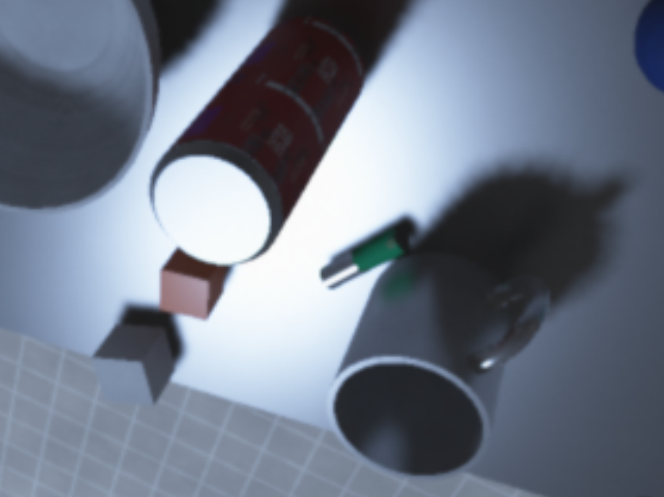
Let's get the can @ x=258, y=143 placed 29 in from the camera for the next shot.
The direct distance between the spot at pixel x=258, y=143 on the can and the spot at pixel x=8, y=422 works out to 17 in.
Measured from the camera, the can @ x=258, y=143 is 14 in away.
